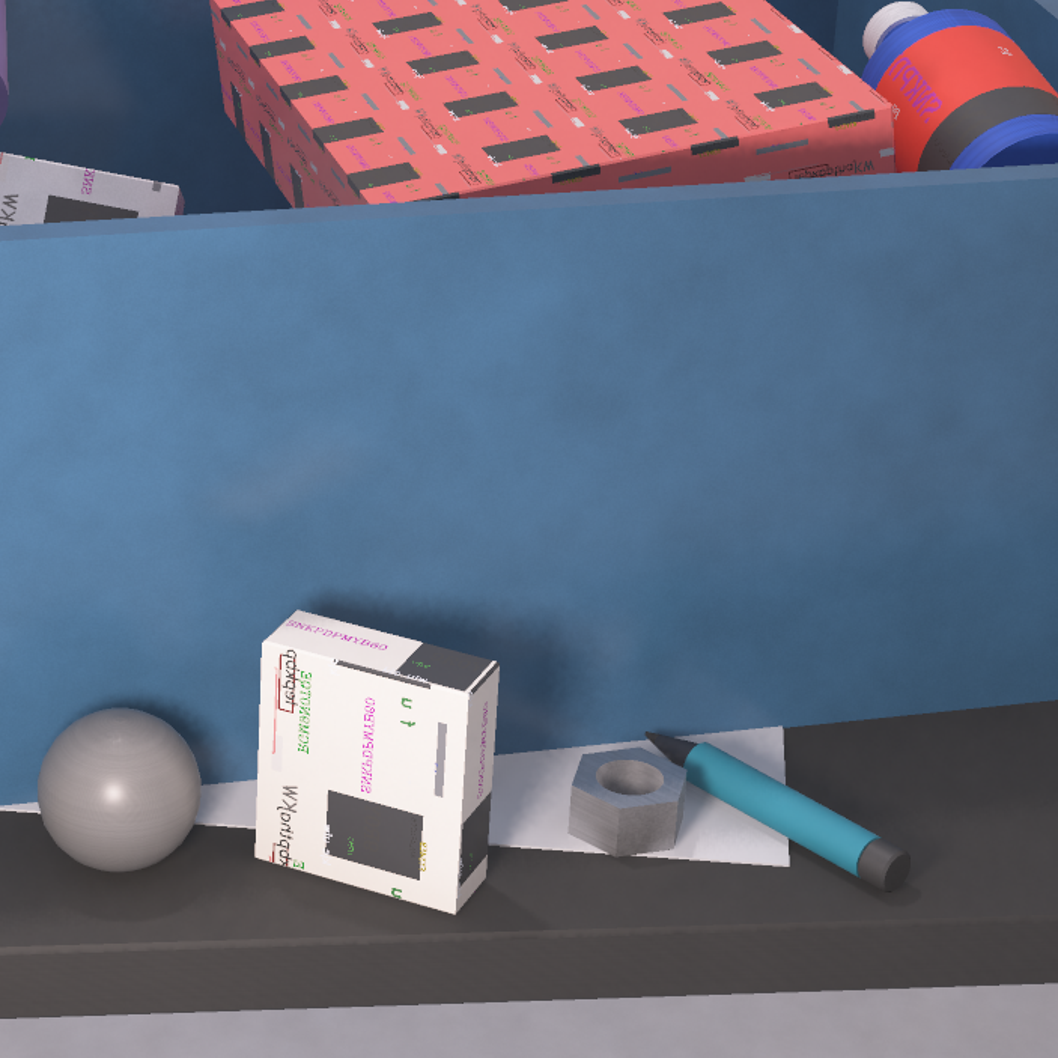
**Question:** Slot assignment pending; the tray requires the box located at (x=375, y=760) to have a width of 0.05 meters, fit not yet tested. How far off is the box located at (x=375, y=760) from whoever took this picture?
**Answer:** 1.28 meters

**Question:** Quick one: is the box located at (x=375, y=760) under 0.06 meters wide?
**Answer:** no

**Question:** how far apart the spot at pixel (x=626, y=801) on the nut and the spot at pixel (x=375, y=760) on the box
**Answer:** 0.1 meters

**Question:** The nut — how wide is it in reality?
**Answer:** 0.04 meters

